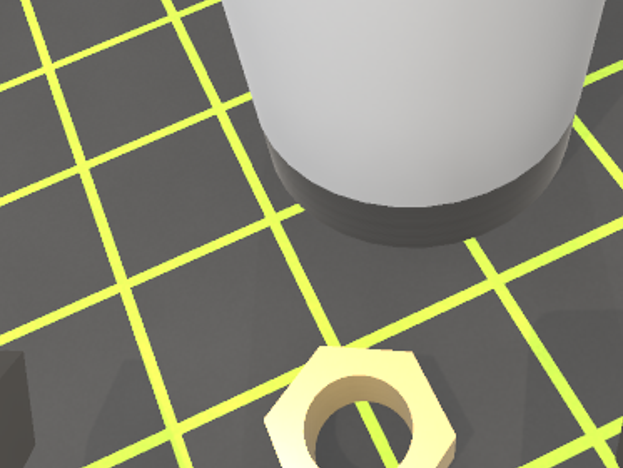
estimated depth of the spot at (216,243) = 15 cm
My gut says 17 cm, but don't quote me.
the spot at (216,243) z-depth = 15 cm
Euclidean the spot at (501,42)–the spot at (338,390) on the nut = 6 cm
